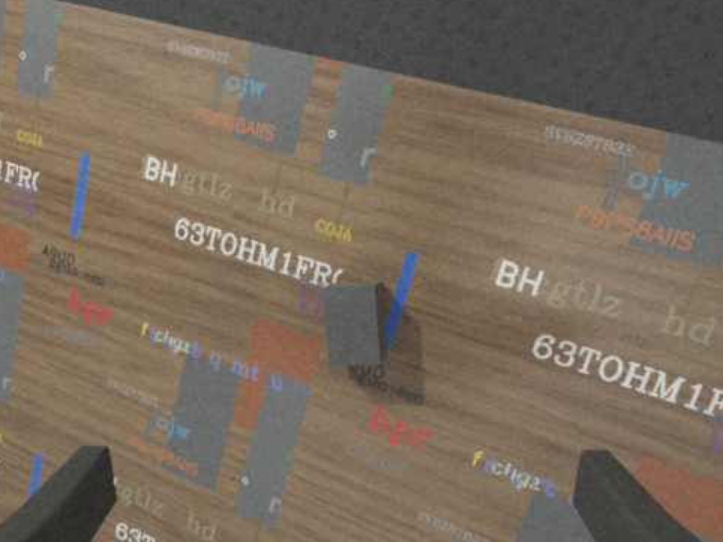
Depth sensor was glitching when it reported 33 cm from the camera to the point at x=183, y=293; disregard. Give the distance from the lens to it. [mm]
250 millimetres

